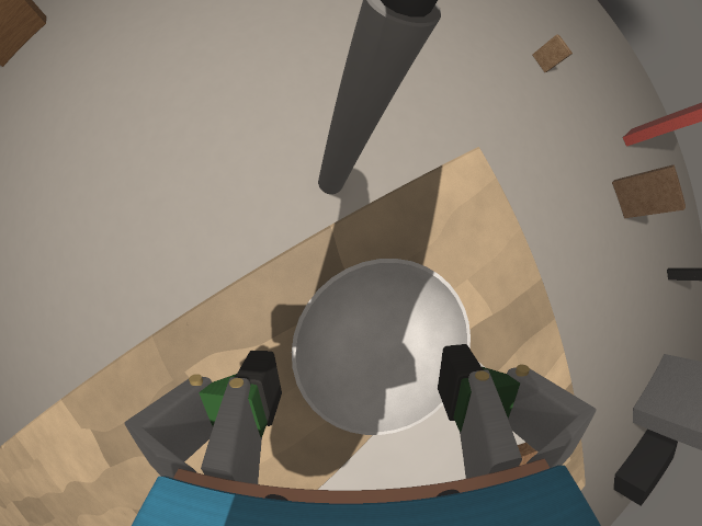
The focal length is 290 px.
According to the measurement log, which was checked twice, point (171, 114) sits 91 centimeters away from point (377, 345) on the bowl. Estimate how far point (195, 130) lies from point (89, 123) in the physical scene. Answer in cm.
Straight line: 46.1 cm.

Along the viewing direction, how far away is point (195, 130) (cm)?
That's 70.6 cm.

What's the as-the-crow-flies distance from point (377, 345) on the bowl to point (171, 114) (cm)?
From what you told me, 91 cm.

